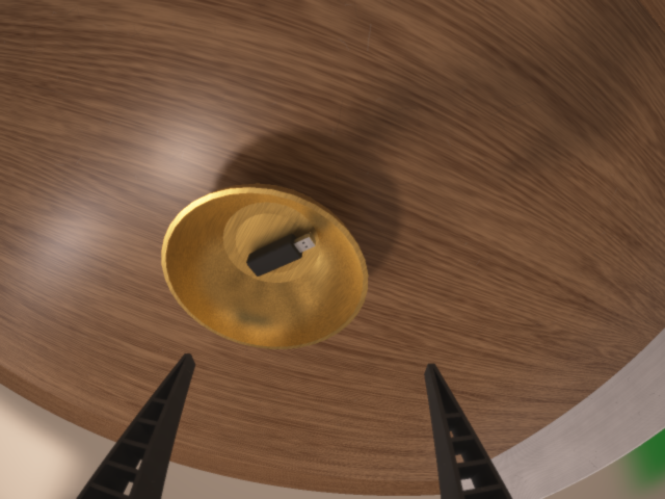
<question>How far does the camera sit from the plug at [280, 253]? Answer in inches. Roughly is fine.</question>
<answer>~9 inches</answer>
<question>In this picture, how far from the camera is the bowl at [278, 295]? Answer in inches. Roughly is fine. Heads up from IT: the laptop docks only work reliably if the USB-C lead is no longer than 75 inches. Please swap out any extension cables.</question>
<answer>~10 inches</answer>
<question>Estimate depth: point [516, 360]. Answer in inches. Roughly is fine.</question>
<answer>~13 inches</answer>
